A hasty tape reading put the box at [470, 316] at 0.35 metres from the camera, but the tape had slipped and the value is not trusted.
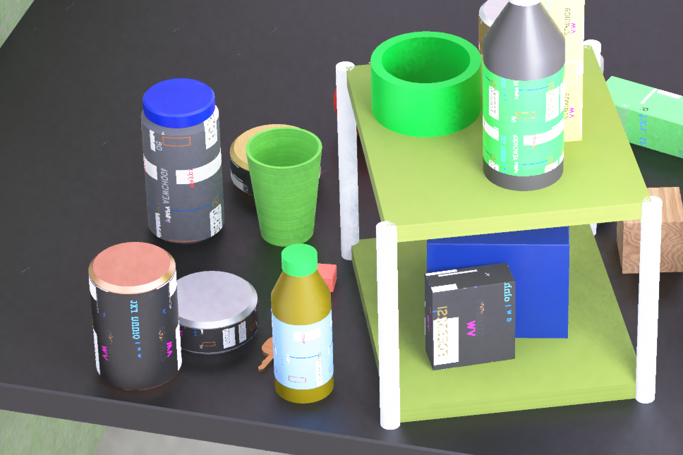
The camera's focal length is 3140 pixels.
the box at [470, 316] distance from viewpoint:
2.67 metres.
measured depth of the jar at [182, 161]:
2.83 metres.
